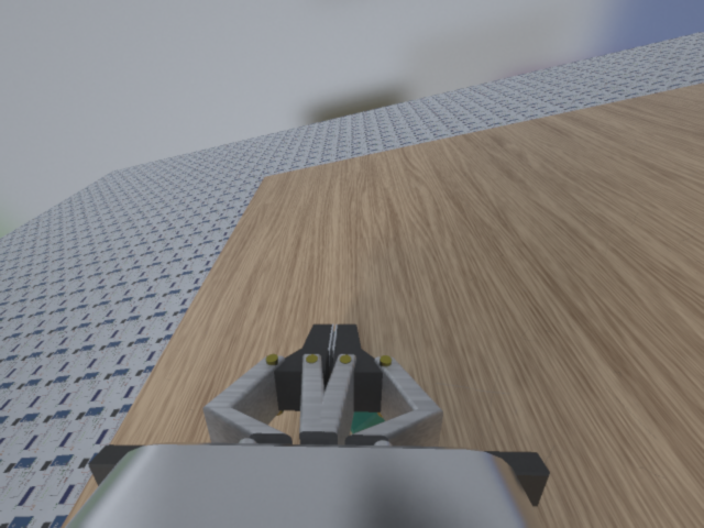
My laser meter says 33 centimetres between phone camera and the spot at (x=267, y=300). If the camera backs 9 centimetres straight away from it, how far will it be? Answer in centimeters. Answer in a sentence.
That would be 42 centimetres.
